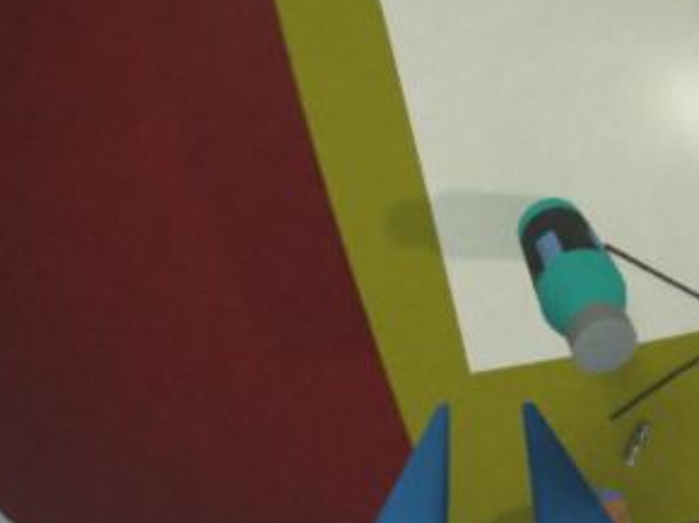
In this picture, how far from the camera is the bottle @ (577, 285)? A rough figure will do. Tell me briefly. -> 0.18 m or so.
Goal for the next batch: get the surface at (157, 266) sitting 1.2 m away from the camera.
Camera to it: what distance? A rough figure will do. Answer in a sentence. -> The camera is 1.25 m from the surface at (157, 266).
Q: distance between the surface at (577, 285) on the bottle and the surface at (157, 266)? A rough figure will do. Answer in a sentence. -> They're about 1.24 m apart.
